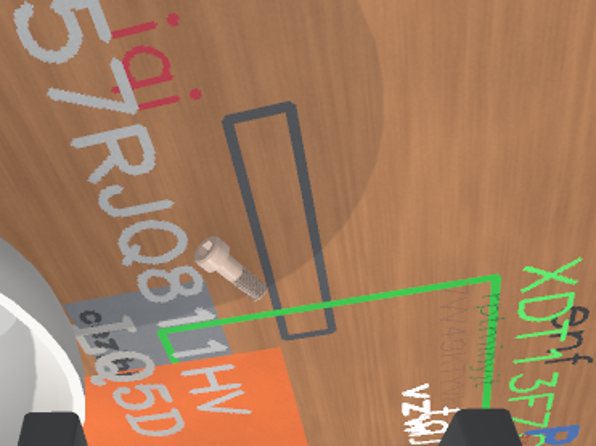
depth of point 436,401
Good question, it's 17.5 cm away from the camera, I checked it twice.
From what you told me, 17.5 cm.
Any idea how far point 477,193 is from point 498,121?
1.6 cm
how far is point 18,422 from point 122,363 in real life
I get 3 cm.
